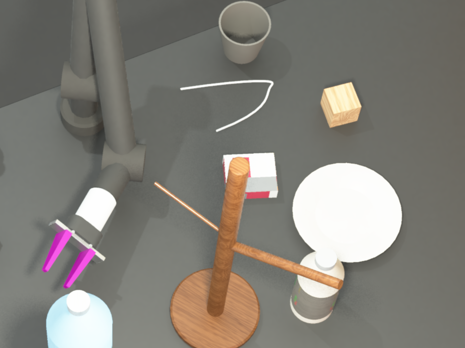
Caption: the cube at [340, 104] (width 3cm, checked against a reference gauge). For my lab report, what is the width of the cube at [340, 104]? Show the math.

Physical span = 3.0 cm (given)
There's nothing to calculate: the width is 3.0 cm.
